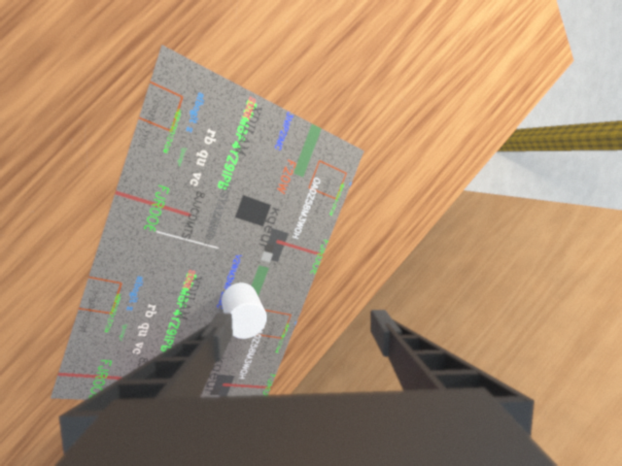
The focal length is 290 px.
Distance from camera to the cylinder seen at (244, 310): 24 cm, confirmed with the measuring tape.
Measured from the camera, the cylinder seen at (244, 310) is 24 cm away.
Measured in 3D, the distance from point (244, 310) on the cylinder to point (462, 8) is 36 cm.
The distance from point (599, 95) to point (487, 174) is 72 cm.
